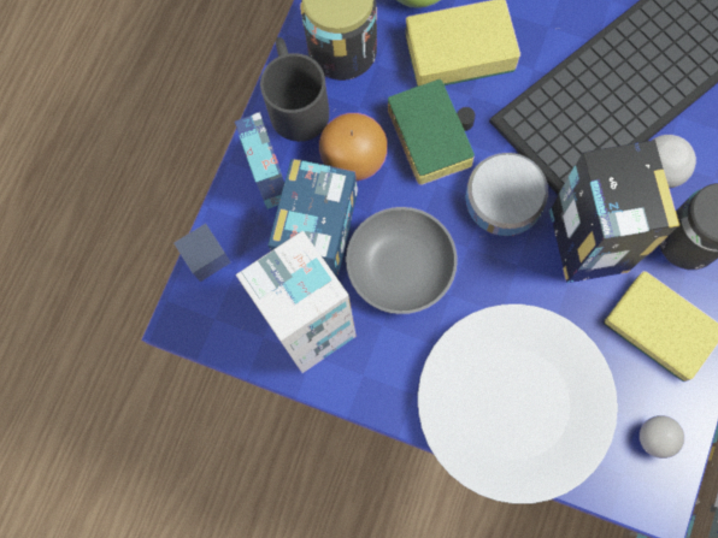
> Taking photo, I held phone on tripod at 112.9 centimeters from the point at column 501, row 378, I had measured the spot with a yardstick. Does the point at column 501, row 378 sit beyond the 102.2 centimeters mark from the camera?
Yes
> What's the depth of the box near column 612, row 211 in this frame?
96.6 centimeters
